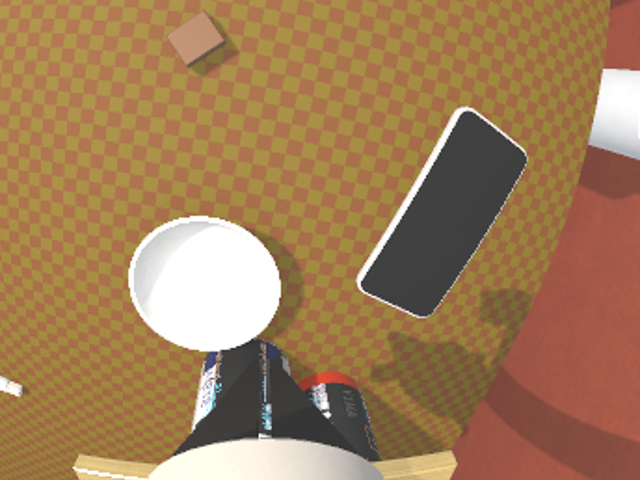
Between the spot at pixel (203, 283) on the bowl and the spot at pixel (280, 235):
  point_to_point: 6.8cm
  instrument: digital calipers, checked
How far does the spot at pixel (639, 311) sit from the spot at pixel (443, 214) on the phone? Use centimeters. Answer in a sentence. As the crow flies, the spot at pixel (443, 214) on the phone to the spot at pixel (639, 311) is 35.3cm.
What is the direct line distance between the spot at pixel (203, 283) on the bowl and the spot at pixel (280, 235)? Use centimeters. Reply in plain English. Straight-line distance, the spot at pixel (203, 283) on the bowl to the spot at pixel (280, 235): 6.8cm.
